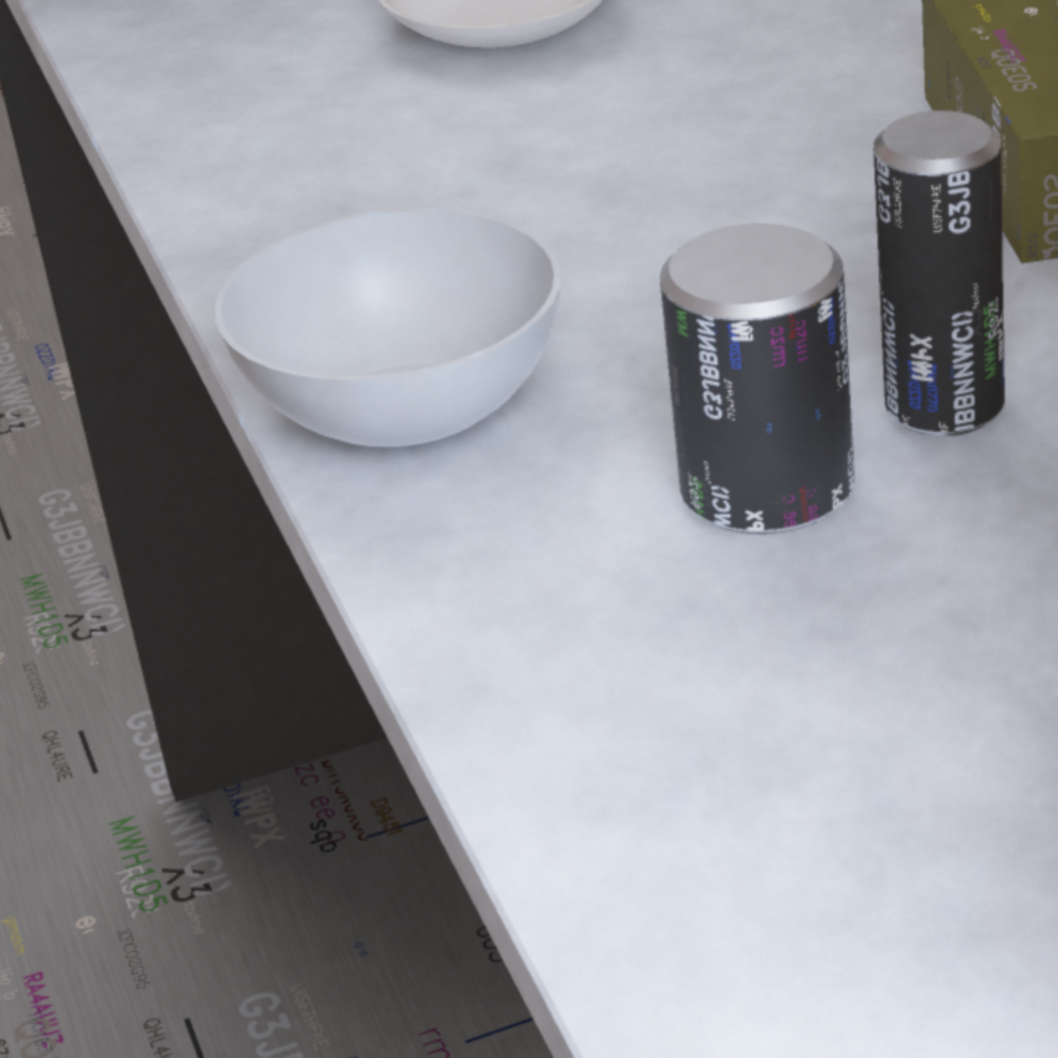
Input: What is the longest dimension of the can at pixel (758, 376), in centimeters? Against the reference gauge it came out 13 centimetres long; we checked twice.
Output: 13 centimetres
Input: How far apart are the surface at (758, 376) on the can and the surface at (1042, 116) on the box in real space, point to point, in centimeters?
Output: roughly 28.3 centimetres
